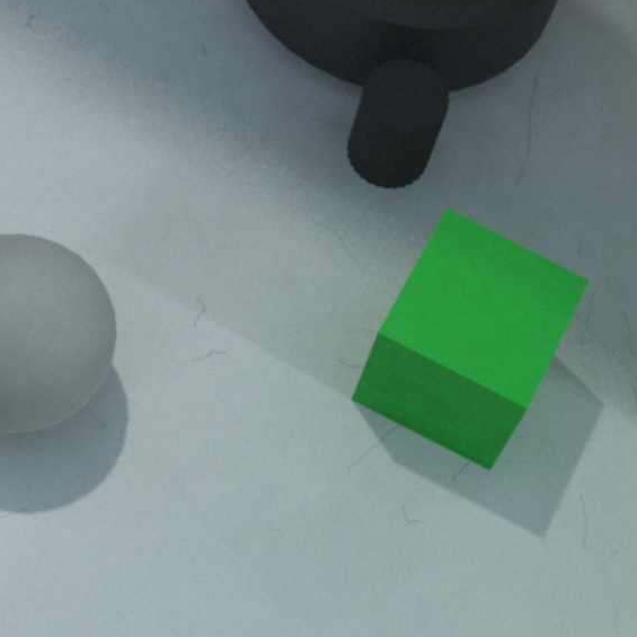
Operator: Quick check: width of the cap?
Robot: 1.9 cm
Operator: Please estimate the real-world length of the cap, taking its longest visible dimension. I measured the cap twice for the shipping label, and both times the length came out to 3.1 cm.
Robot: 3.1 cm
